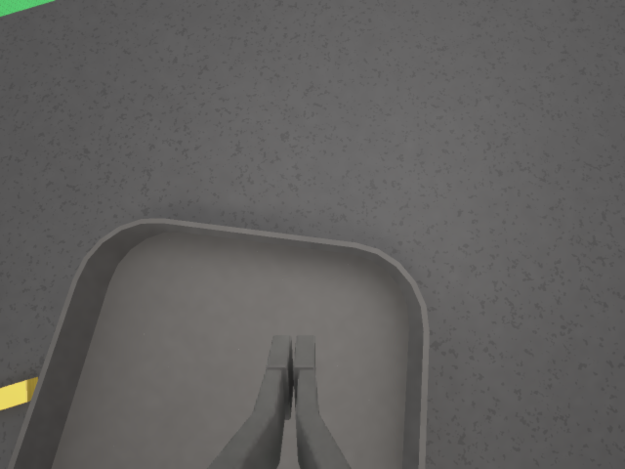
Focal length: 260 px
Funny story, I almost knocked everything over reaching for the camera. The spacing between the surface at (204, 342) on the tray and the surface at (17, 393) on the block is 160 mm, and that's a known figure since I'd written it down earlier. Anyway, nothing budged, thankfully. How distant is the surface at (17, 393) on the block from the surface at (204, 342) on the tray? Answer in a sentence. The answer is 160 mm.
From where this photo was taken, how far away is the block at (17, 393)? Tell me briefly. 217 mm from the camera.
